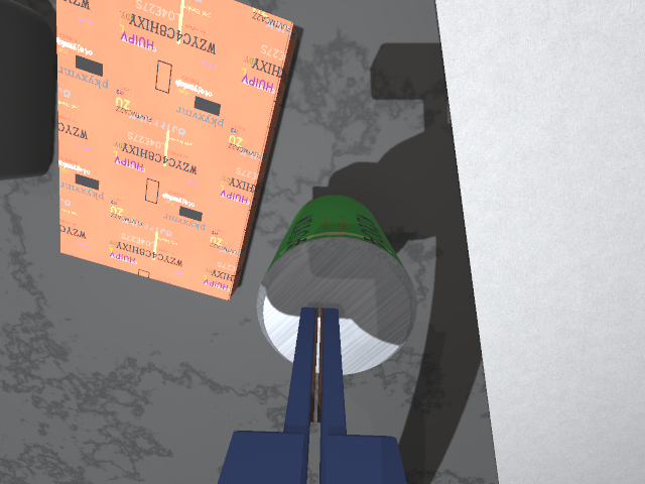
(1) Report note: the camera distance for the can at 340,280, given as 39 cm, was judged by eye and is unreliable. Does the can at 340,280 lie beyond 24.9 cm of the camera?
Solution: no
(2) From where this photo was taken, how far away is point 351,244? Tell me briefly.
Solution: 11.1 cm or so.
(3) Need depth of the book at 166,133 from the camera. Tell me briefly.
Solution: About 18.1 cm.
